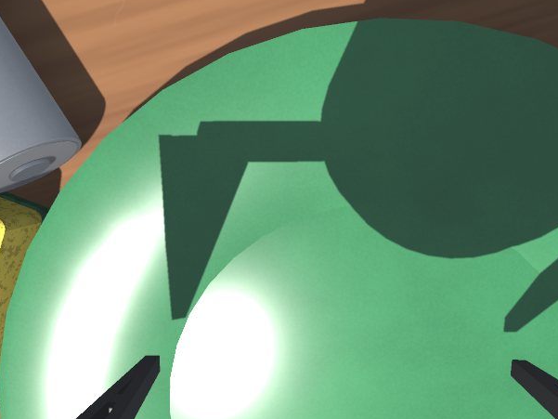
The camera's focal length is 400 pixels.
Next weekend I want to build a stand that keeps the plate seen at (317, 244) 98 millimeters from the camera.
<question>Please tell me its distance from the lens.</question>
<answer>131 millimeters</answer>
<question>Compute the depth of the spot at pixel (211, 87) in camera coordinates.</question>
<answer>115 millimeters</answer>
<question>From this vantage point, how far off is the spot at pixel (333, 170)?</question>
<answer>124 millimeters</answer>
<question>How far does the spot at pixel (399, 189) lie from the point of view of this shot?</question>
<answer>126 millimeters</answer>
